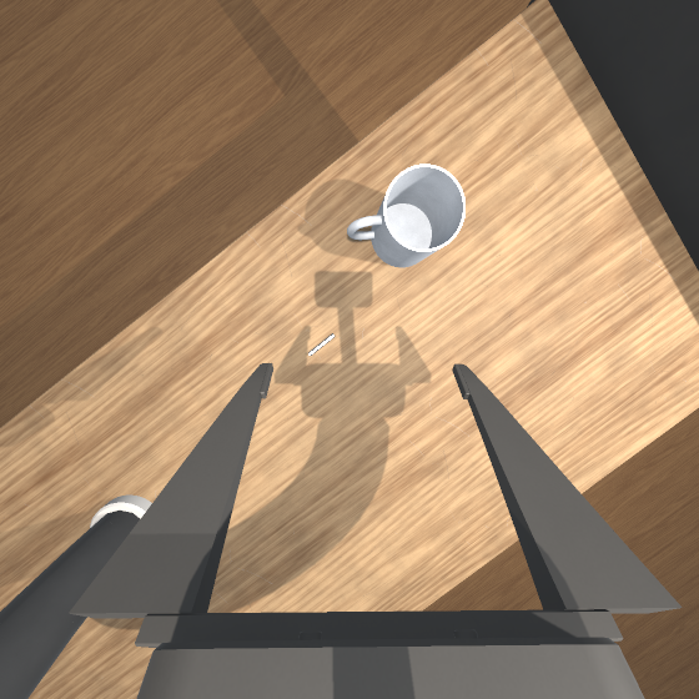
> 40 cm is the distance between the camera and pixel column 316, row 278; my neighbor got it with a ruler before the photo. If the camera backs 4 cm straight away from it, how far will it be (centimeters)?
44
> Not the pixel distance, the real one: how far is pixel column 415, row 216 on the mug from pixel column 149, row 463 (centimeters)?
52
